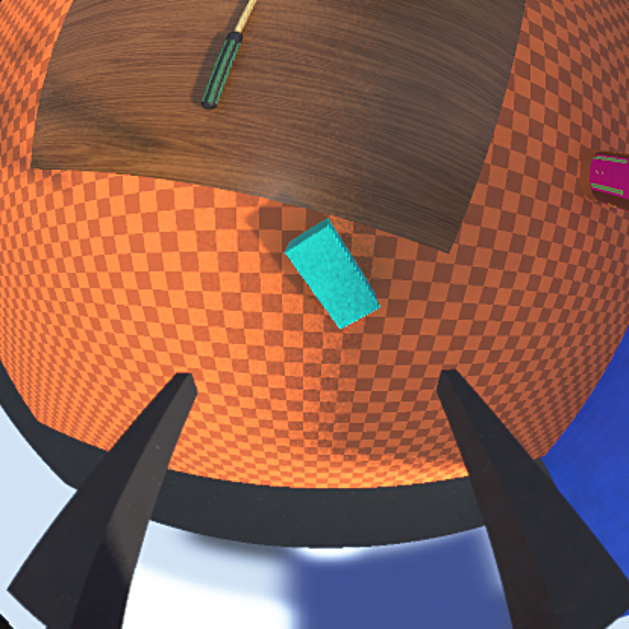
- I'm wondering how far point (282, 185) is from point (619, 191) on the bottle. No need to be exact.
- The vector from point (619, 191) on the bottle to point (282, 185) has a length of 0.3 m.
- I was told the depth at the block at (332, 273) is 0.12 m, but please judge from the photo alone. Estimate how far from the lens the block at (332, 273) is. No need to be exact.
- Along the camera's viewing axis, the block at (332, 273) is 0.2 m out.
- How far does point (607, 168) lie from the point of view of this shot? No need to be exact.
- The depth at point (607, 168) is 0.13 m.
